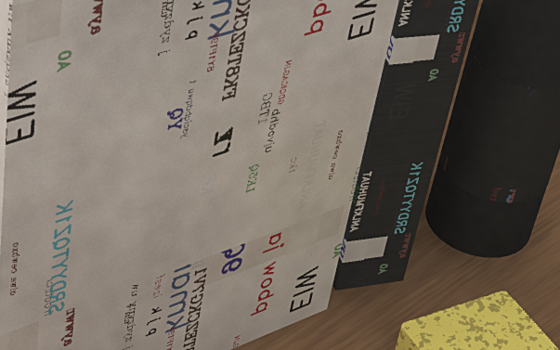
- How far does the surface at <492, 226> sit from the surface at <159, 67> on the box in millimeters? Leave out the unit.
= 283
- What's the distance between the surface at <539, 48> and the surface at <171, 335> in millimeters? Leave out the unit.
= 226
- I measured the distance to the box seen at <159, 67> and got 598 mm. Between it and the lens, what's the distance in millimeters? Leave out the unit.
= 598
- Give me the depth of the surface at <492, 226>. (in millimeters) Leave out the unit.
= 821
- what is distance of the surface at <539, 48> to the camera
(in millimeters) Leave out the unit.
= 748
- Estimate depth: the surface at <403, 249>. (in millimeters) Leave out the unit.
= 793
